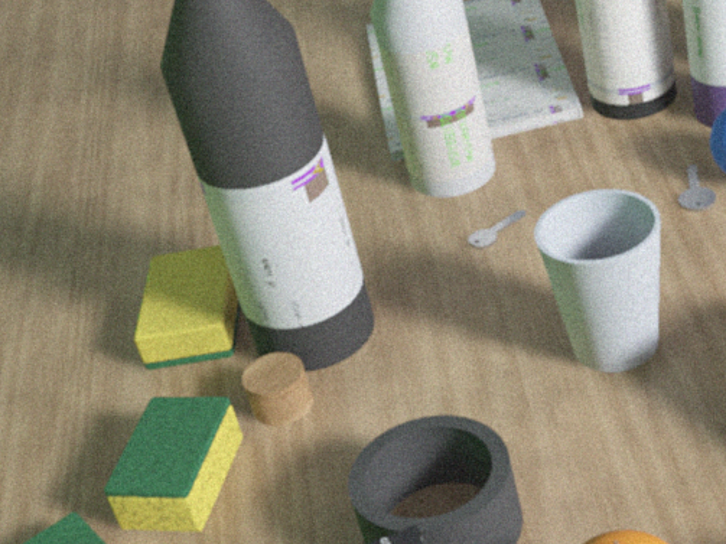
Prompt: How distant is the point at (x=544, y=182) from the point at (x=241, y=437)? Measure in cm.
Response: 33.1 centimetres.

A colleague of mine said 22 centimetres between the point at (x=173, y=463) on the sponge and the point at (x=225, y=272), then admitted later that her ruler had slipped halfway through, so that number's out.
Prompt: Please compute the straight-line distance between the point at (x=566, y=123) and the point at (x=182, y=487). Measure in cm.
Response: 48.5 centimetres.

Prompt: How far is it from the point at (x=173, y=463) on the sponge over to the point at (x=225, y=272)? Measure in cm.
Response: 20.9 centimetres.

